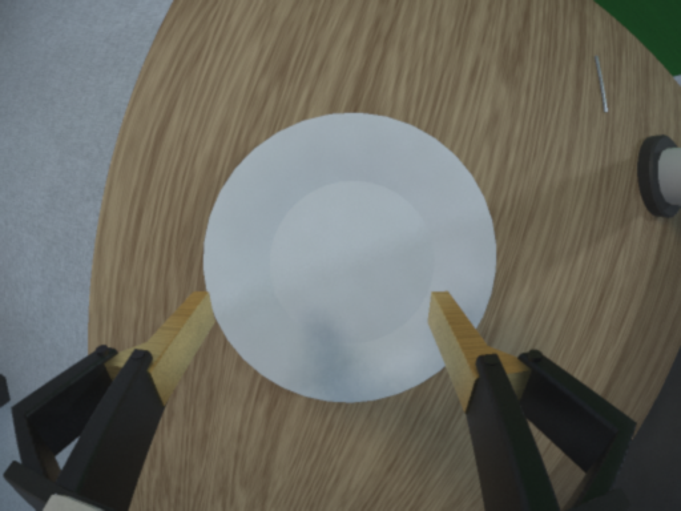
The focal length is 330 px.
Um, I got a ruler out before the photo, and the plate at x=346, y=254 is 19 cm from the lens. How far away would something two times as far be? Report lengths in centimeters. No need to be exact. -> 38 cm
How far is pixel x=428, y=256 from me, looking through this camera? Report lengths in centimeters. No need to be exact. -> 19 cm
